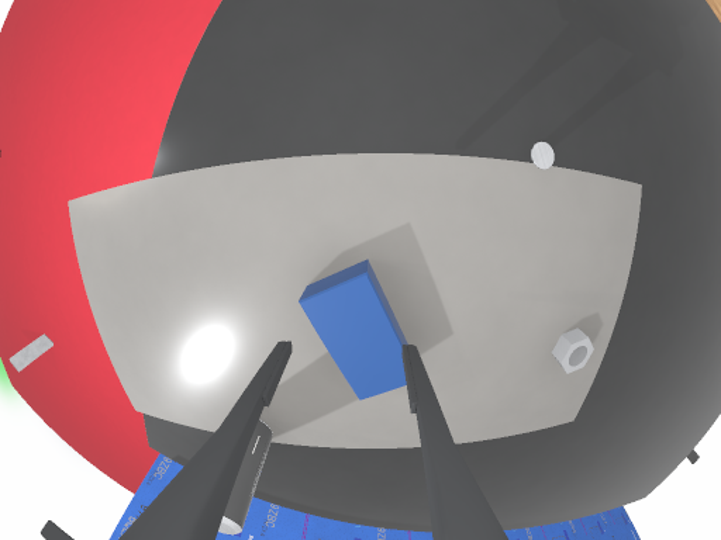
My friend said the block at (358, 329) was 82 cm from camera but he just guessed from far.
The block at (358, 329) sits 20.6 cm from the camera.
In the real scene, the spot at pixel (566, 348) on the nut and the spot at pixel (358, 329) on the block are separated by 20.5 cm, point to point.
